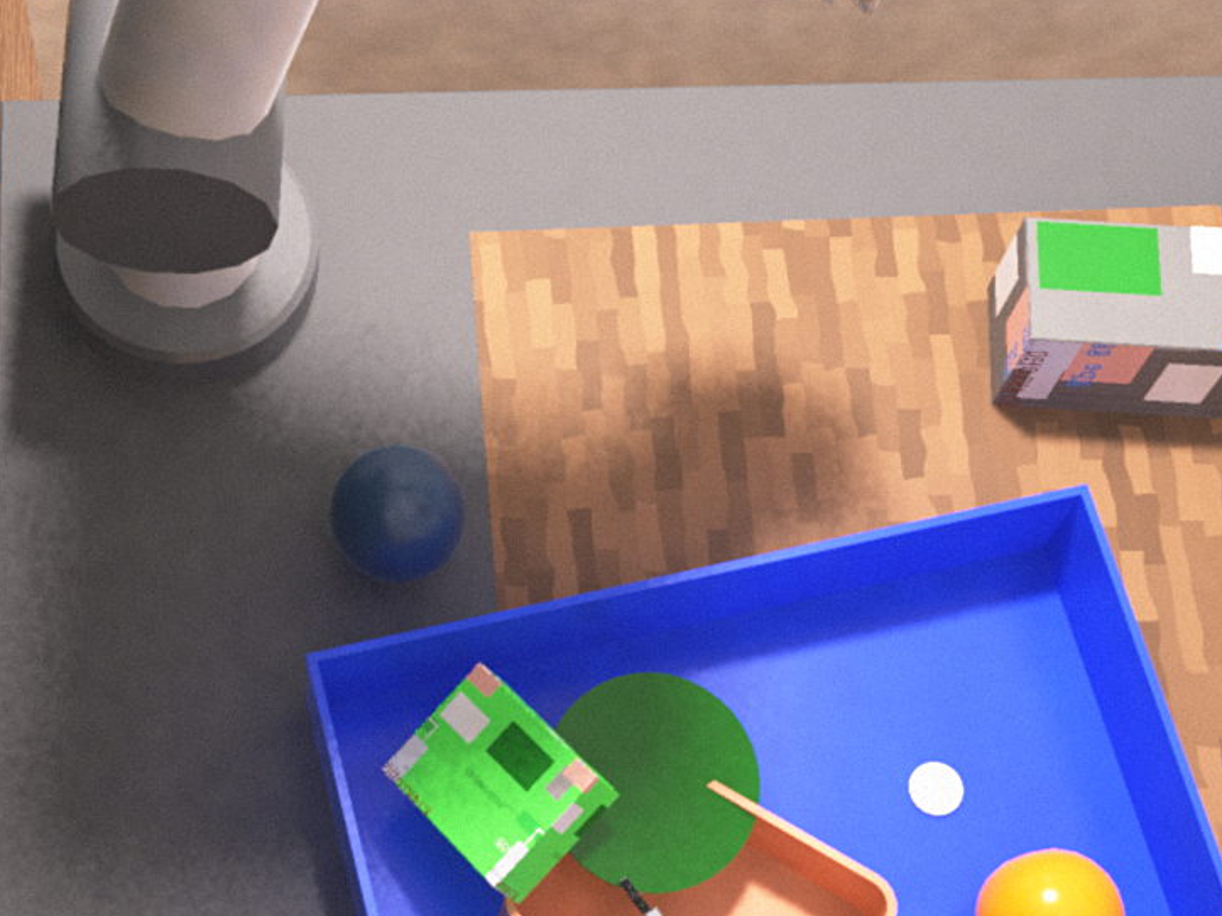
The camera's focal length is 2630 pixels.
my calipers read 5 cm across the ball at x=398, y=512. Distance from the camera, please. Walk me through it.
Actual span = 5.0 cm (given)
Edges: (330, 513), (465, 513)
Span in the image = 465 - 330 = 135 px
Depth = focal length * actual span / span in the image = 2630 * 5.0 / 135 = 97.4 cm
